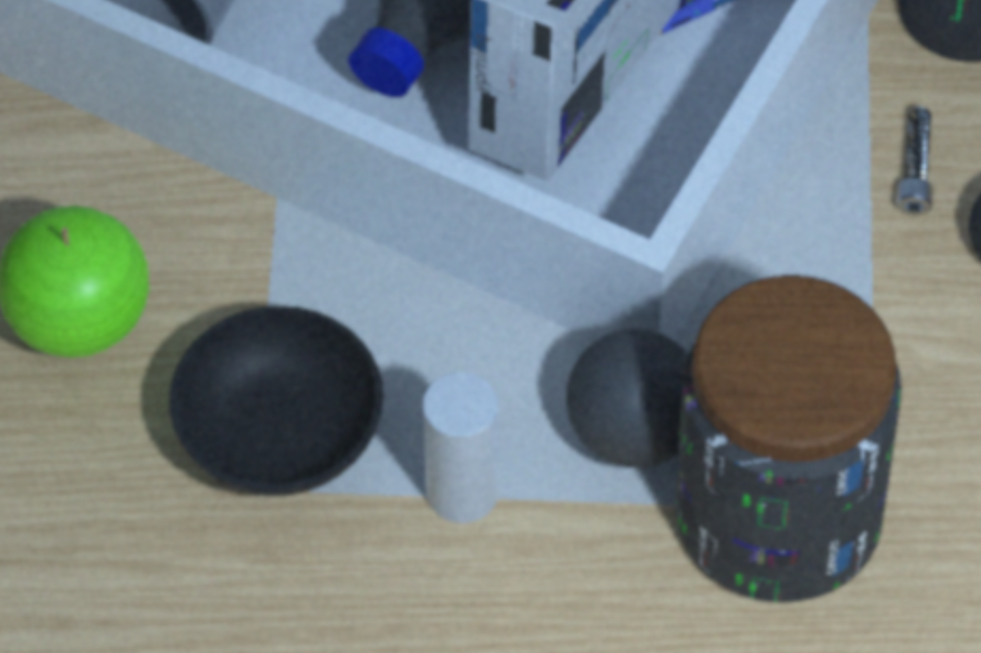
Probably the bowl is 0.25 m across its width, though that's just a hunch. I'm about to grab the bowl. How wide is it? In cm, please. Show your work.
Depth ≈ 169.4 cm
Edges: (205, 470), (348, 327)
Size in pixels = √((348 - 205)² + (470 - 327)²) = 202 px
Focal length ≈ 4120 px
Actual size = depth × size in pixels / focal length = 169.4 × 202 / 4120 = 8.3 cm
